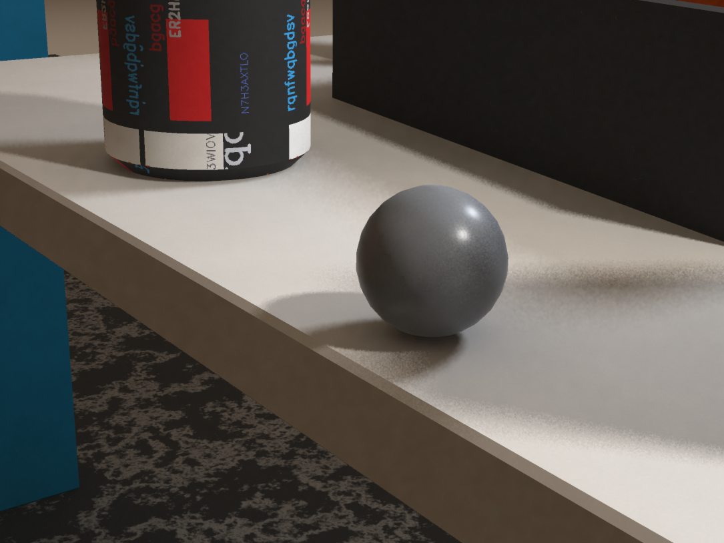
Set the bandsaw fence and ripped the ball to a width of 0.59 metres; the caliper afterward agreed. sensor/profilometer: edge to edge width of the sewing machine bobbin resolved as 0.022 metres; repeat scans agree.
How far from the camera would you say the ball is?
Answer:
0.29 metres
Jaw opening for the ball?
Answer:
I think there's been a mix-up: it looks like 0.039 metres, not 0.59 metres.
